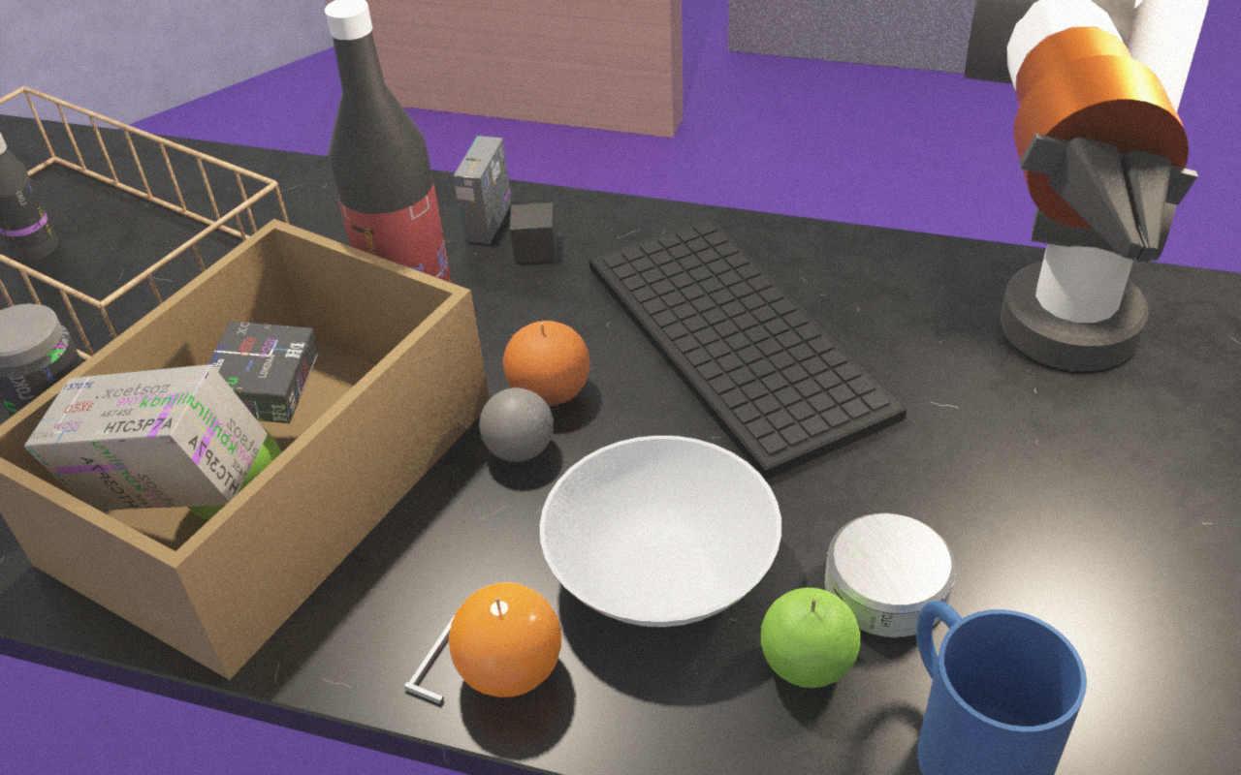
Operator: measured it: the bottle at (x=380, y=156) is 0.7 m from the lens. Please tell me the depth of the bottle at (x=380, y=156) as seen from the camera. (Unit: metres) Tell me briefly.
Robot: Relative to the camera, the bottle at (x=380, y=156) sits at a depth of 0.7 m.
